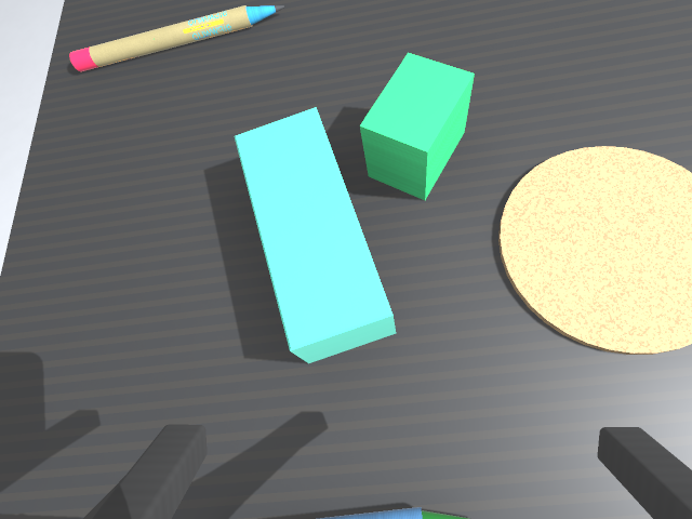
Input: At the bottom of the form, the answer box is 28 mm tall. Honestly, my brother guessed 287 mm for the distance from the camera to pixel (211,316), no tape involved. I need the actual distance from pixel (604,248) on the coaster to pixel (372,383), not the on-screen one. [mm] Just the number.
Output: 123
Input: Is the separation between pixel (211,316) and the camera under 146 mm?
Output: No.
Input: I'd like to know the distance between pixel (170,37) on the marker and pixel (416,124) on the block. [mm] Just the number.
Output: 193
